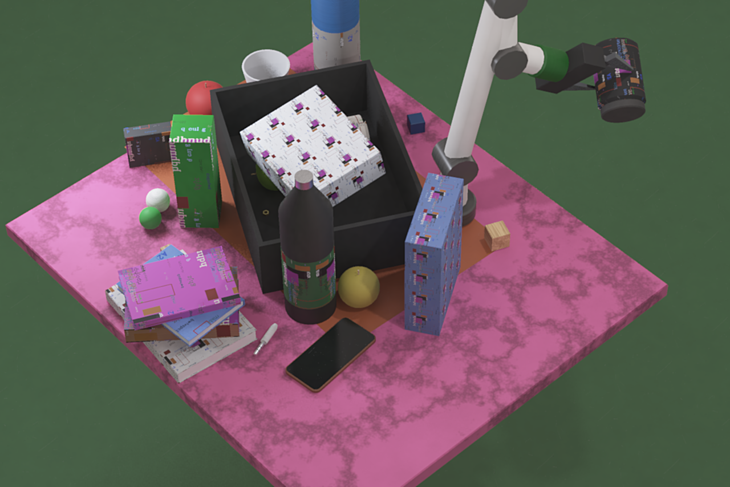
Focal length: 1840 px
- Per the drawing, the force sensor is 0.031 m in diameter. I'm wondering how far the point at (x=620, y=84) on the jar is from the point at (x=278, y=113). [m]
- 0.6 m
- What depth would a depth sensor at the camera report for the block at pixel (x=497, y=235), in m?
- 3.19 m
